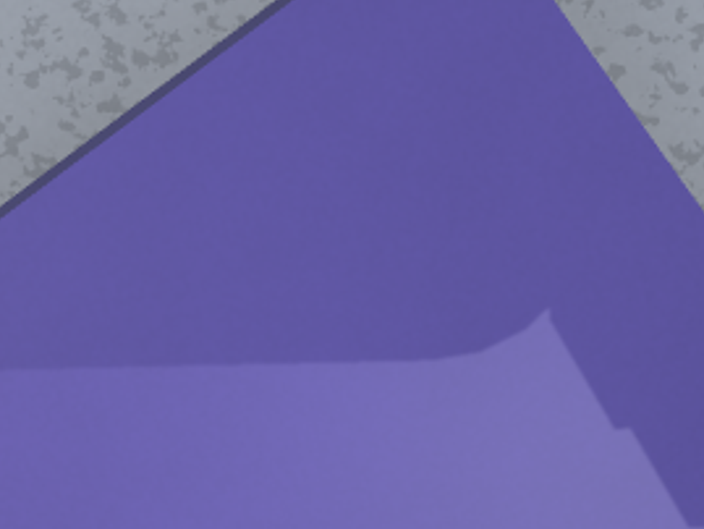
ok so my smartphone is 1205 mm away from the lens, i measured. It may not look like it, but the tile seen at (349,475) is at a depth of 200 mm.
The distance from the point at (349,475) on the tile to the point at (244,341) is 18 mm.
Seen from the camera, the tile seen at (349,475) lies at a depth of 200 mm.
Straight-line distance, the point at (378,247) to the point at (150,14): 34 mm.
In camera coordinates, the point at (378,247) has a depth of 194 mm.
